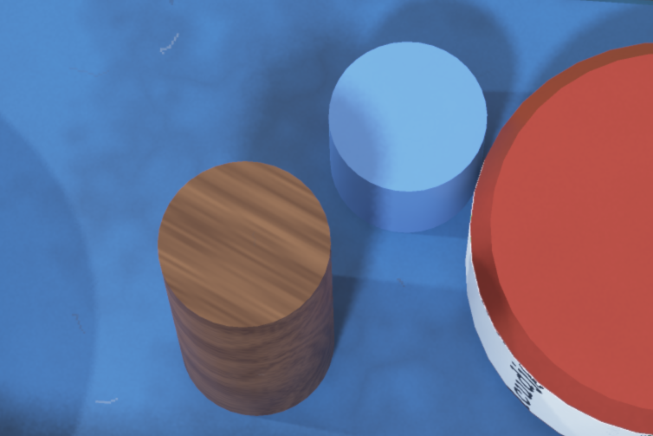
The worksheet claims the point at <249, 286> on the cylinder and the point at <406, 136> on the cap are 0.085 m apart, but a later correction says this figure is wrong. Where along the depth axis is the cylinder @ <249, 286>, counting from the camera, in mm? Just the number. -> 543
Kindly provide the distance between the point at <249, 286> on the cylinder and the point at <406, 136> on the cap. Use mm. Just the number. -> 69
